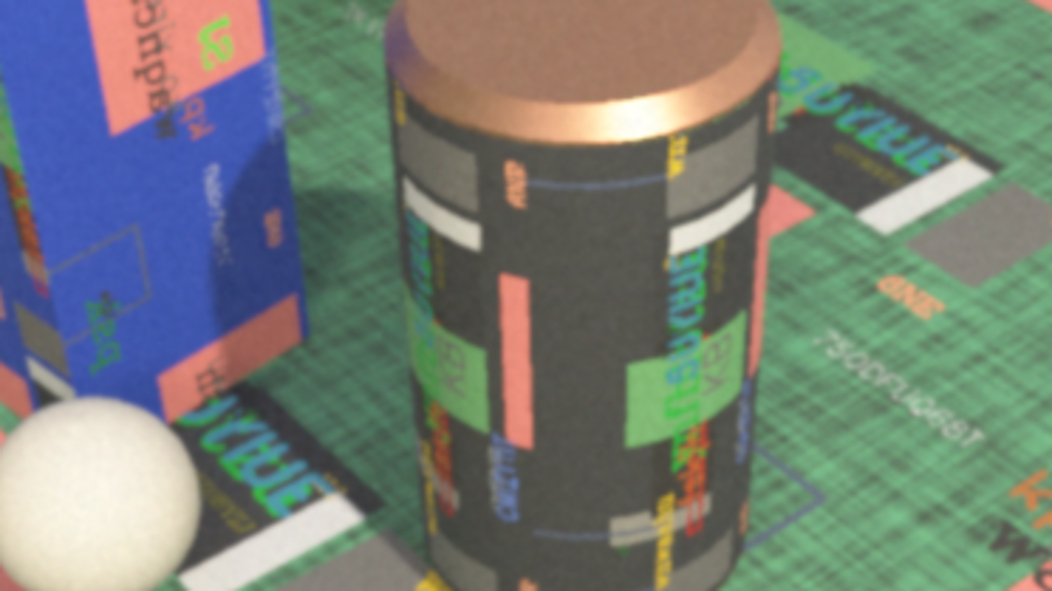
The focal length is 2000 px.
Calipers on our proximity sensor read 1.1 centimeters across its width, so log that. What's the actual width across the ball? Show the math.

Depth ≈ 37.7 cm
Opposite edges: (14, 580), (166, 428)
Apparent size = √((166 - 14)² + (580 - 428)²) = 215 px
Real size = depth · apparent size / focal length = 37.7 · 215 / 2000 = 4.1 cm
